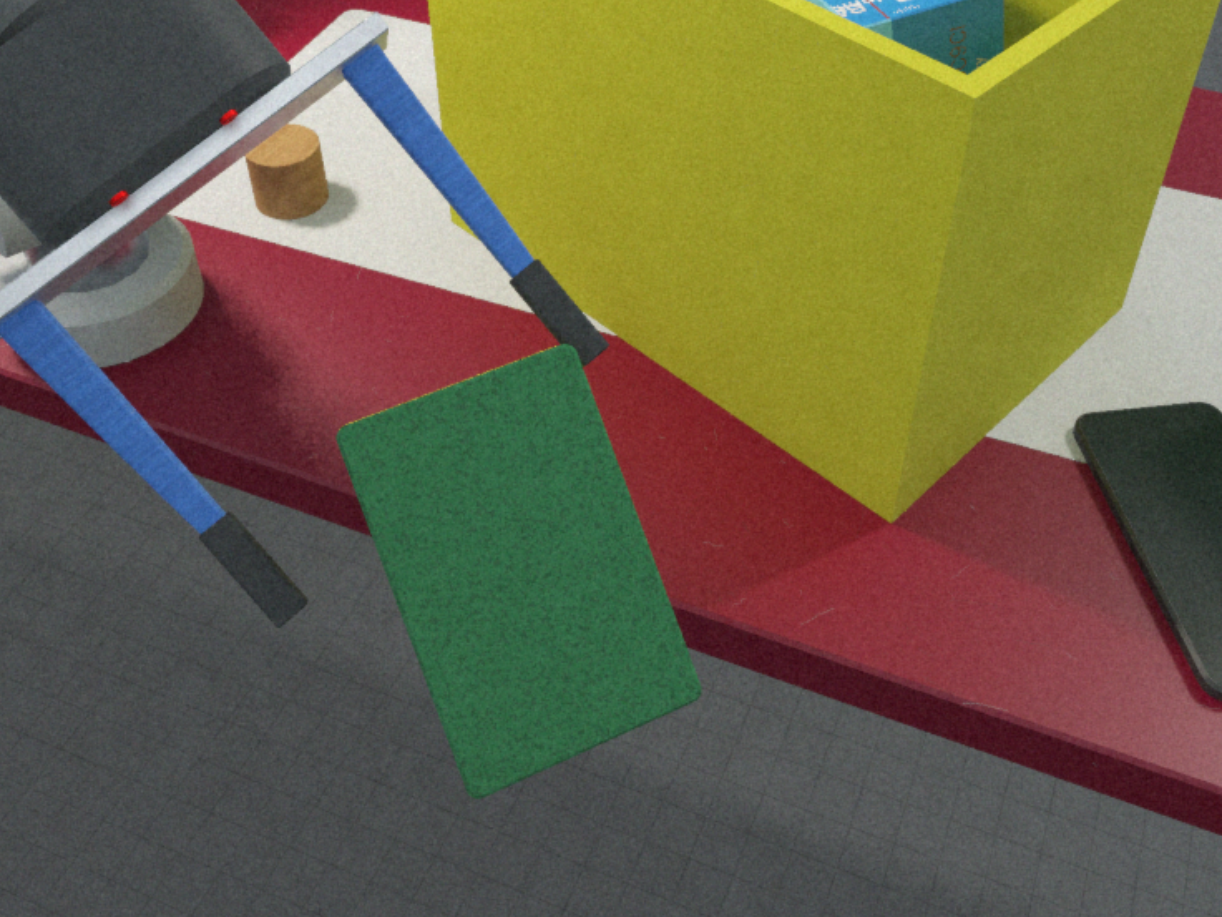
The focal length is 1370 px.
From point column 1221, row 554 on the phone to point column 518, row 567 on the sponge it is 35 centimeters.
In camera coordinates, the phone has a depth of 58 centimeters.
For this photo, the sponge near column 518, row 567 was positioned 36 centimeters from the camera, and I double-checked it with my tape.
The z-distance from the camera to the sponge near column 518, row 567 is 36 centimeters.
